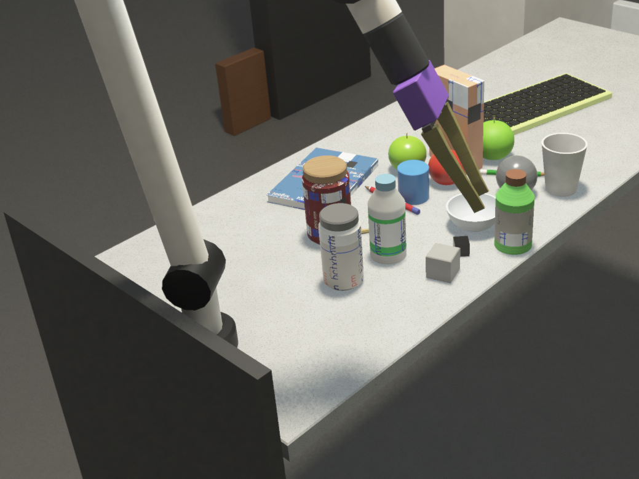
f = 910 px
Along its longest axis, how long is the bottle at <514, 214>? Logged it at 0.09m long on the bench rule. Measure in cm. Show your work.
True size = 9.0 cm (as stated)
No estimate is needed, so the answer is 9.0 cm.
